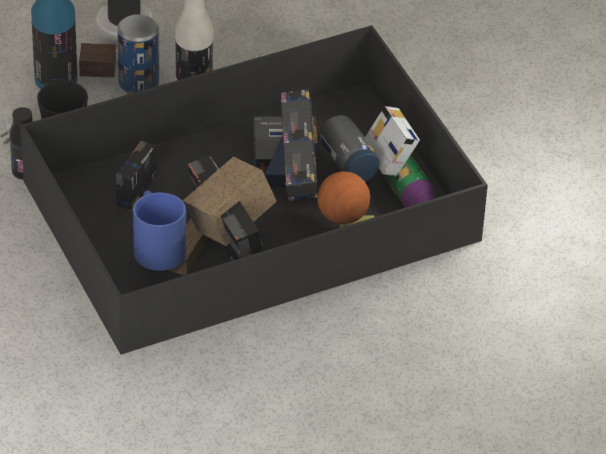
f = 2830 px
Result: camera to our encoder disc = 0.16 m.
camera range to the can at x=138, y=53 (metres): 4.5
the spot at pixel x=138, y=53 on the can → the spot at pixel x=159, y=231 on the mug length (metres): 0.43
